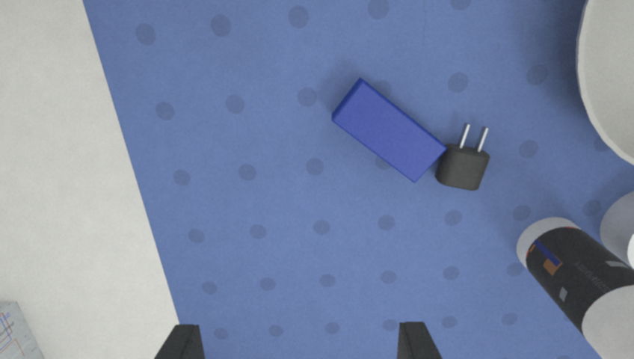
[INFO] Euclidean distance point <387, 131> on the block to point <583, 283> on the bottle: 14.9 centimeters
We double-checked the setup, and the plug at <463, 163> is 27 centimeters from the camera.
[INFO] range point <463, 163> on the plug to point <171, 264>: 26.8 centimeters
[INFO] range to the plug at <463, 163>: 27 centimeters
